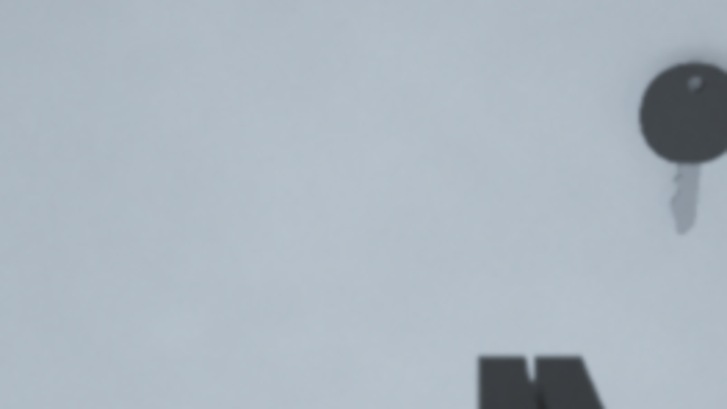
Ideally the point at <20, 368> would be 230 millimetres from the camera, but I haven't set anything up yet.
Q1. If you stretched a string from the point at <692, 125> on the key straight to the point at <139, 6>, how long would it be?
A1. 144 millimetres

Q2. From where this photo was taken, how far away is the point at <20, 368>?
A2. 262 millimetres

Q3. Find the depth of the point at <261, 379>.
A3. 253 millimetres

